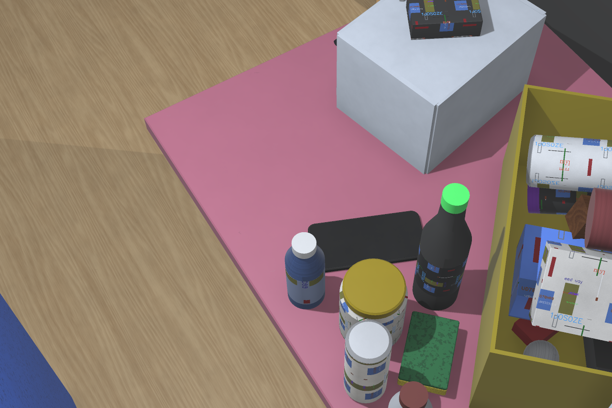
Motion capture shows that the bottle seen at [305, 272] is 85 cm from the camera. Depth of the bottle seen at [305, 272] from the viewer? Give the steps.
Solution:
Distance = 85.0 cm (given)
There's nothing to calculate: the depth is 85.0 cm.
